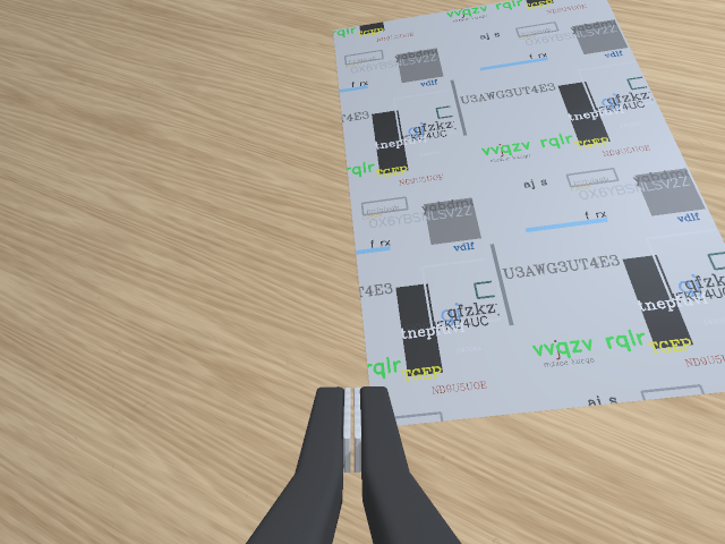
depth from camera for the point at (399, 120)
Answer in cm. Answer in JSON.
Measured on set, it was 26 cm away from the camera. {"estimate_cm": 26}
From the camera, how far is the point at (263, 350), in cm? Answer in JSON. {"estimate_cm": 21.4}
